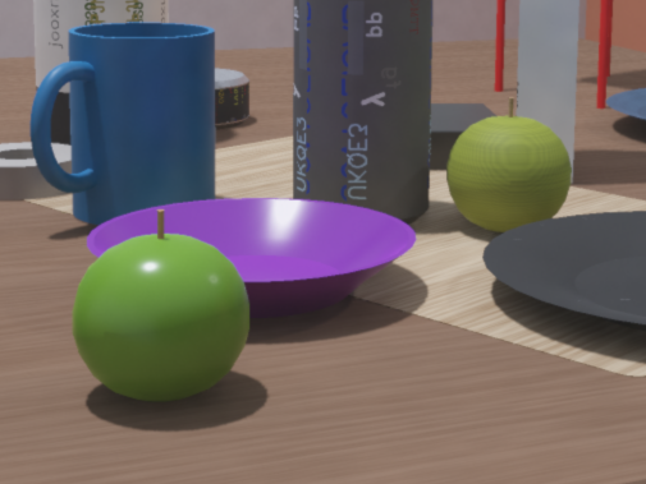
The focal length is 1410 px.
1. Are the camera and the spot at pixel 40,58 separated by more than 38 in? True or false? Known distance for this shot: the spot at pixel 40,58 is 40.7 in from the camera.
true
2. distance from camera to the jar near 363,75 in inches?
31
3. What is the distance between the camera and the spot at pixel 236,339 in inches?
21.6
